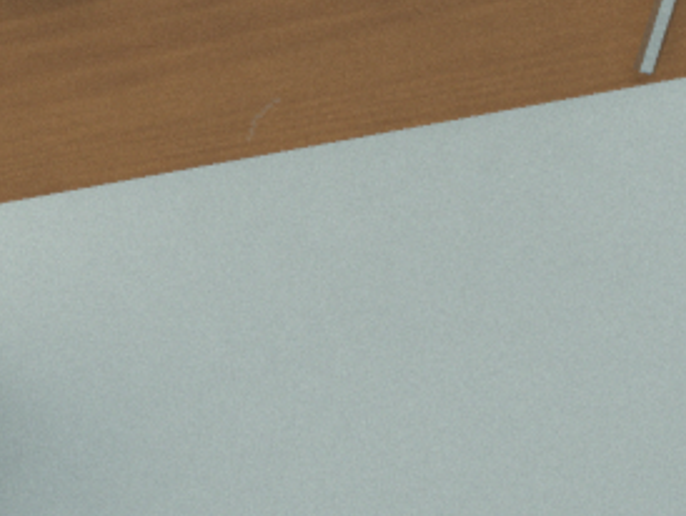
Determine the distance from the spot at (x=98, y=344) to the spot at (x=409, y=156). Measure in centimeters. roughly 6.5 centimeters
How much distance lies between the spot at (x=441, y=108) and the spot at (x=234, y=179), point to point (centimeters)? roughly 3.8 centimeters
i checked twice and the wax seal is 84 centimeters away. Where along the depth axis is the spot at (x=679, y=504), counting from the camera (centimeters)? roughly 28.1 centimeters
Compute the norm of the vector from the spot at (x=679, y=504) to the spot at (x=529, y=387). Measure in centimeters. roughly 3.6 centimeters
